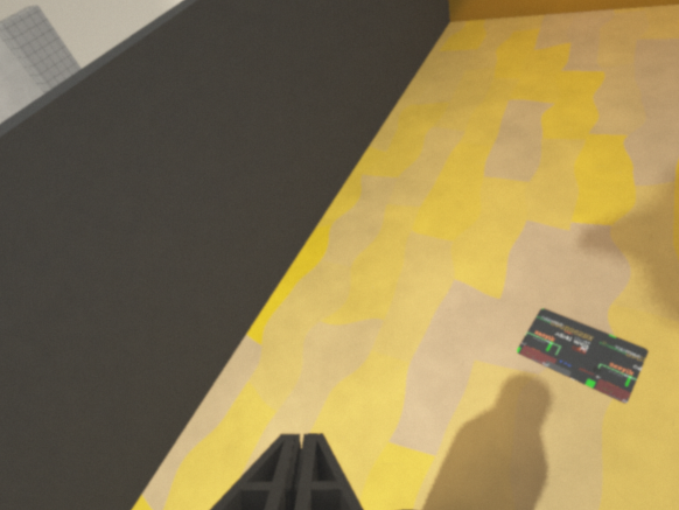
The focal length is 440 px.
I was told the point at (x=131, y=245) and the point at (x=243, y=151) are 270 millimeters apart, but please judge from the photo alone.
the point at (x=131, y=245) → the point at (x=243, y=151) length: 143 millimeters
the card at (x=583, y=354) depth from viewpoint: 367 millimeters
